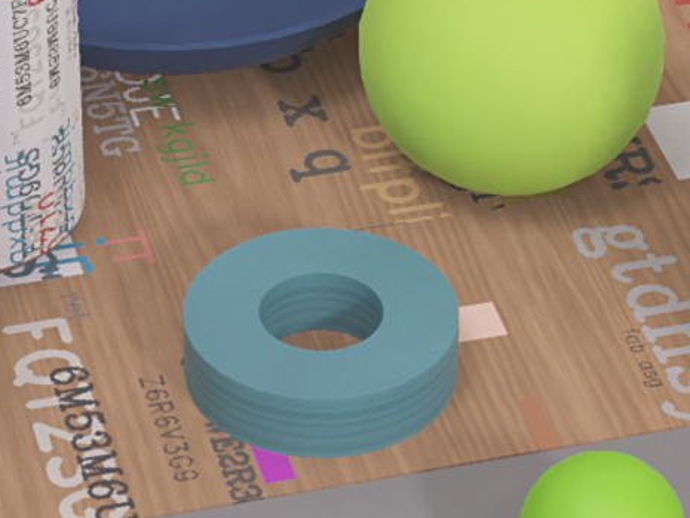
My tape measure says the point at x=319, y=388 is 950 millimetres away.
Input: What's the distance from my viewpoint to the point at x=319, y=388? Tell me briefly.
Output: 950 millimetres from the camera.
